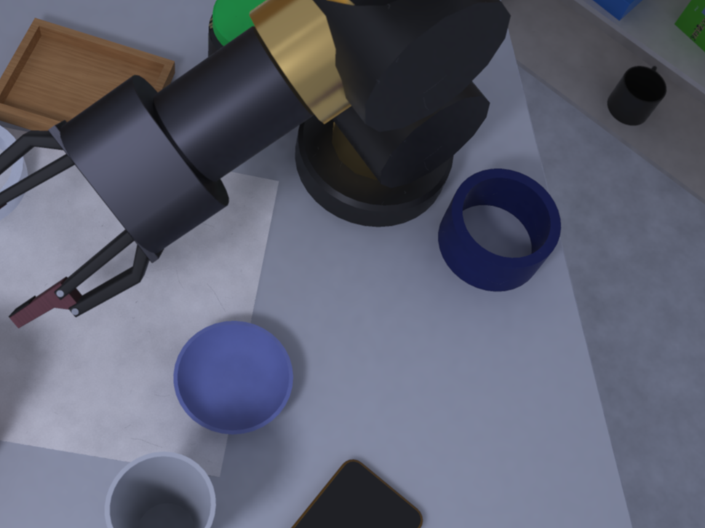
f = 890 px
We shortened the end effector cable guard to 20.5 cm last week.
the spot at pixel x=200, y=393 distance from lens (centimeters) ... 68.3
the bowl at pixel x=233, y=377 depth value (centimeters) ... 69.3
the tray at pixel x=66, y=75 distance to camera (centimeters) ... 78.9
